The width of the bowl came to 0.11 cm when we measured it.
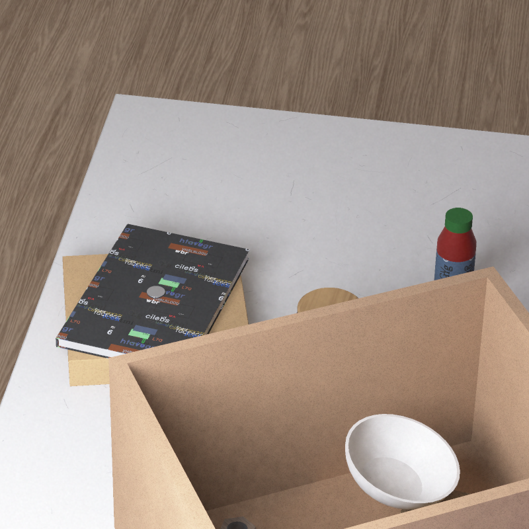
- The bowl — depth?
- 2.24m
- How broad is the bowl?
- I think there's been a mix-up: it looks like 0.11m, not 0.11 cm.
